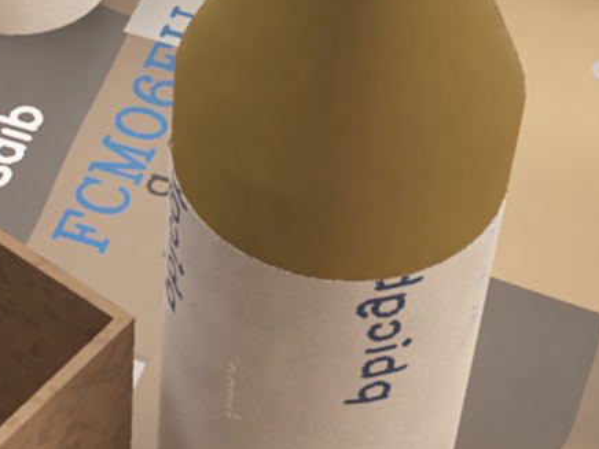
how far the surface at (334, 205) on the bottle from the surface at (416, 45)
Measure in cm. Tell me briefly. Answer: Roughly 2.8cm in a straight line.
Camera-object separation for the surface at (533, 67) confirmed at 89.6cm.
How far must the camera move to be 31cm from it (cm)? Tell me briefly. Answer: Going by the figure you gave, it's 58.6cm.
